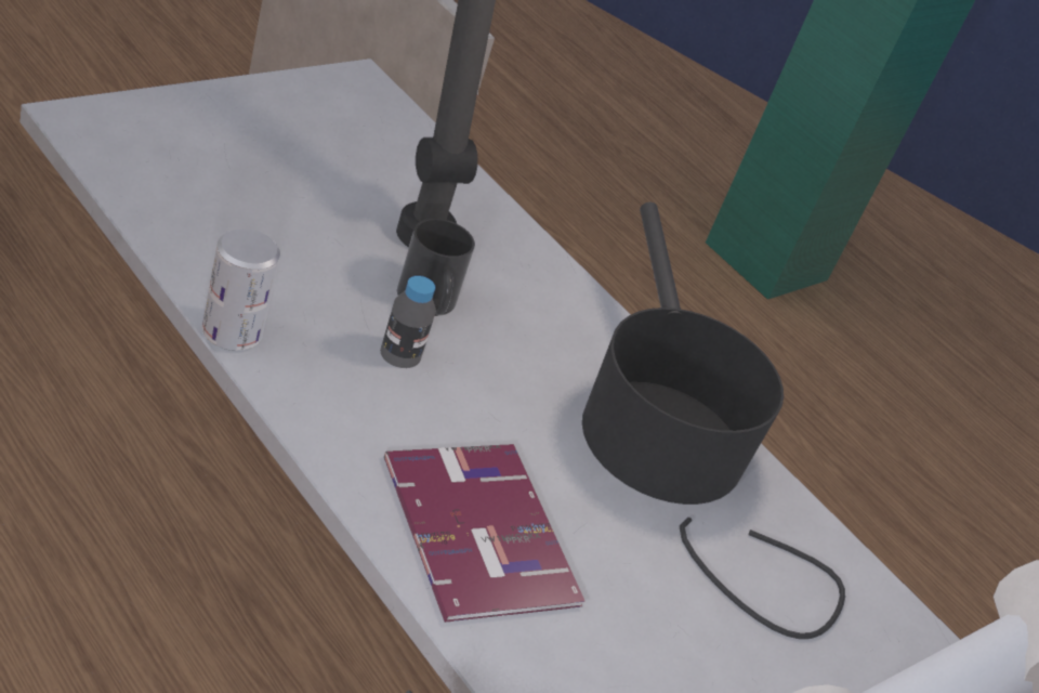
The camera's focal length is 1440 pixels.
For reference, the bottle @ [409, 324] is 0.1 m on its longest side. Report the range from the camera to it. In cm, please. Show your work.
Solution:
Physical size ≈ 10.0 cm (given)
Edges: (397, 366), (423, 277)
Size in pixels = √((423 − 397)² + (366 − 277)²) = 93 px
Distance = focal length × physical size ÷ size in pixels = 1440 × 10.0 ÷ 93 = 154.8 cm
